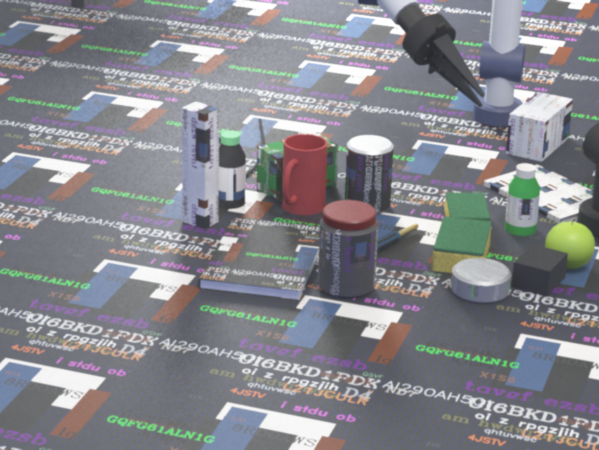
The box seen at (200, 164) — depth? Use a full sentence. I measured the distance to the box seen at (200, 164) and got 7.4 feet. The distance from the camera to the box seen at (200, 164) is 7.4 feet.
